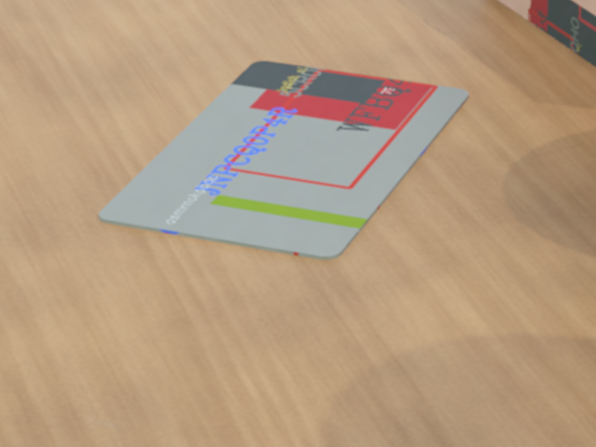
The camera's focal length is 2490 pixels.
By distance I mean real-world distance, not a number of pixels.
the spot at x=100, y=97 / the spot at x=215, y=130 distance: 3.4 cm
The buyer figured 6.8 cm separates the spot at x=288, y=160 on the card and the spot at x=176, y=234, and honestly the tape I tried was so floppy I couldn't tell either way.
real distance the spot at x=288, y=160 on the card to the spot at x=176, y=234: 3.9 cm
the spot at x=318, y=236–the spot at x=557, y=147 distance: 6.7 cm
